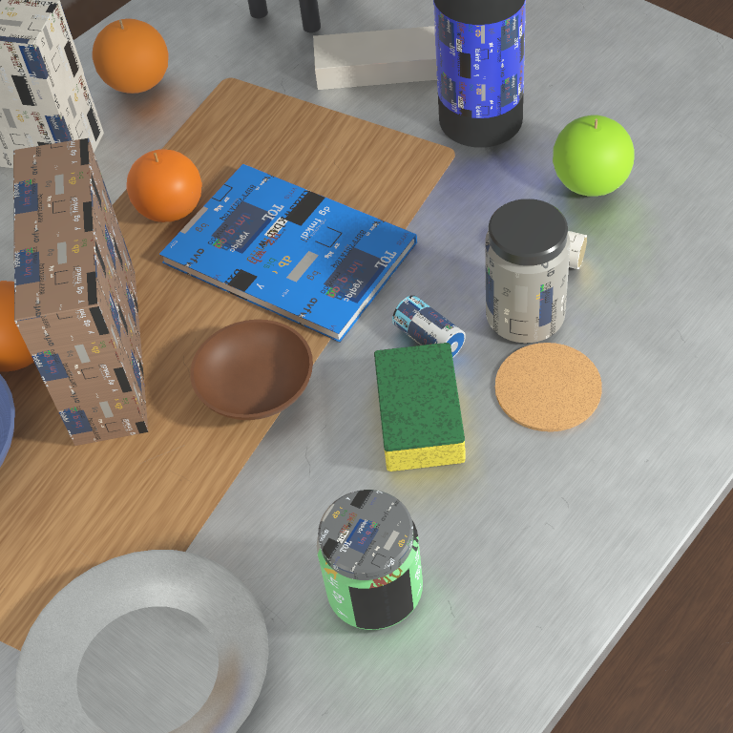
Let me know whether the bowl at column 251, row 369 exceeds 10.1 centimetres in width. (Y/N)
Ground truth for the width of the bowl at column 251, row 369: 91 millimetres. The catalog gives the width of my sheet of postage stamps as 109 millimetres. N.
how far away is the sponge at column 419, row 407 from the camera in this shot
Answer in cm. 92.2
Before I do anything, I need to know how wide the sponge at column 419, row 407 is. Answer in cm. 5.7
